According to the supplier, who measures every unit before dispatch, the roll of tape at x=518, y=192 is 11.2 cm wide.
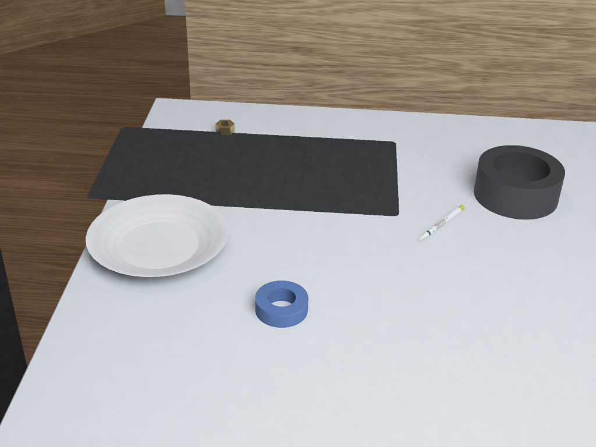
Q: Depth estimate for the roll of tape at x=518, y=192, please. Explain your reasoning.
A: Real span ≈ 11.2 cm (given)
Edge pixels: (476, 174), (561, 189)
Span in pixels = sqrt((561 - 476)^2 + (189 - 174)^2) = 86 px
Focal length ≈ 850 px
Distance = focal length * real span / span in pixels = 850 * 11.2 / 86 = 110.7 cm
